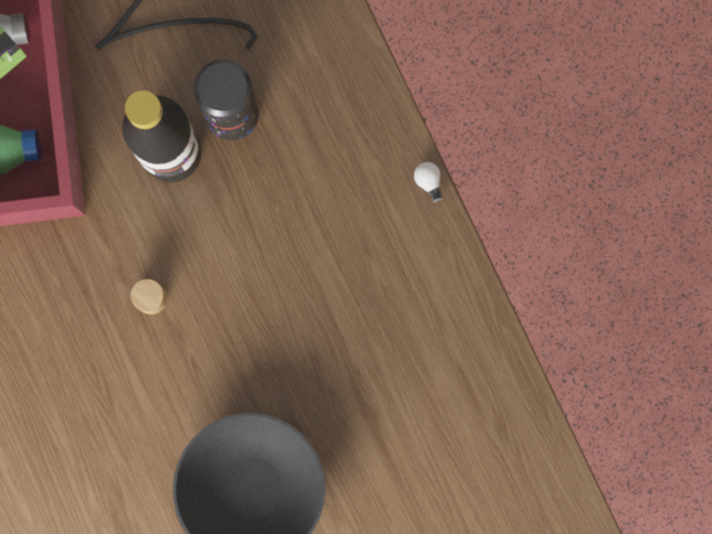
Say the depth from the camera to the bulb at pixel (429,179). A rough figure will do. roughly 163 centimetres
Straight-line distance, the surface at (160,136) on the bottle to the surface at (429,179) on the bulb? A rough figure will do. roughly 29 centimetres
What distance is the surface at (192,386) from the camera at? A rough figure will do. roughly 163 centimetres
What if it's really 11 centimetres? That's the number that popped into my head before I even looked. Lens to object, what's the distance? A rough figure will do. roughly 163 centimetres
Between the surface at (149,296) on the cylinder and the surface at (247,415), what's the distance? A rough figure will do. roughly 15 centimetres
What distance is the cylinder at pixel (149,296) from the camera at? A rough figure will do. roughly 160 centimetres
